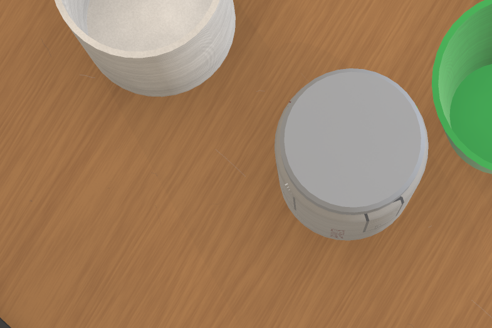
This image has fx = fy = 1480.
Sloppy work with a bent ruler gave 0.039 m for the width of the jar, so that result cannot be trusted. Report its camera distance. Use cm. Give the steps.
True size ≈ 6.9 cm
Endpoints: (276, 163), (428, 145)
Size in the image = √((428 - 276)² + (163 - 145)²) = 153 px
Distance from the camera = focal length · true size / size in the image = 1480 · 6.9 / 153 = 66.7 cm
